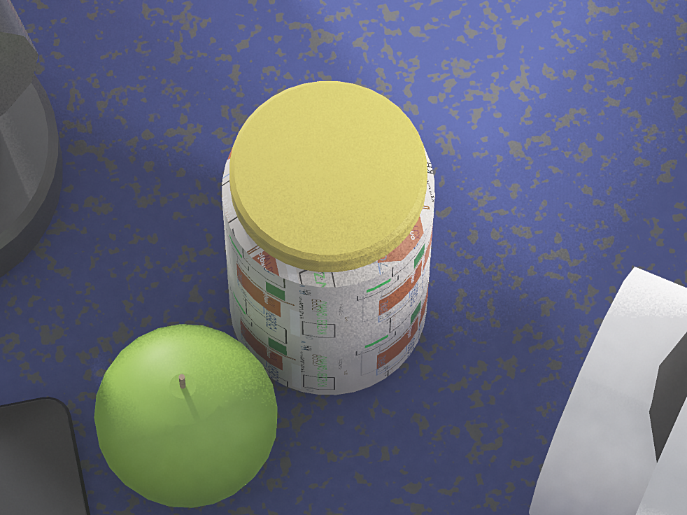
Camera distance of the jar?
Approximately 1.32m
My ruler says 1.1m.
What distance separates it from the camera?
1.1m
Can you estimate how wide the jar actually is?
Approximately 0.07m
